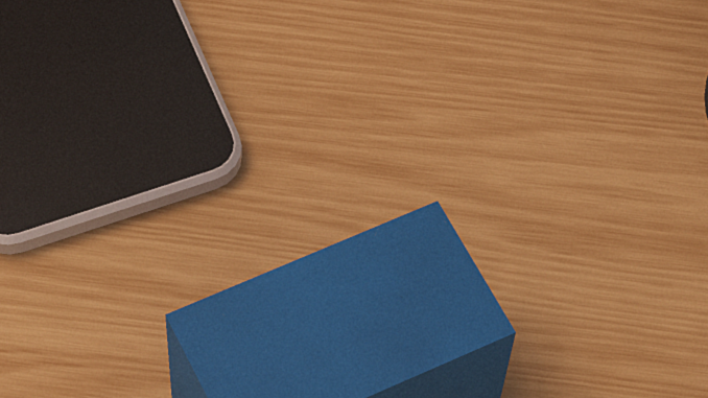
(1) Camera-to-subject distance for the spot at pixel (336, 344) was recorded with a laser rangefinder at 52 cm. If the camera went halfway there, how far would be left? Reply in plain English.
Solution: That would be 26 cm.
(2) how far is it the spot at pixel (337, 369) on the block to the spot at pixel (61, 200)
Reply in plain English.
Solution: 11.4 cm
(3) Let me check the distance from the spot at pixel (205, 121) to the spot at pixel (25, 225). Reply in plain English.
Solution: It comes to 5.9 cm.
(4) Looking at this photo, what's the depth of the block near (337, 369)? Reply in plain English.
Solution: The camera is 51.7 cm from the block near (337, 369).
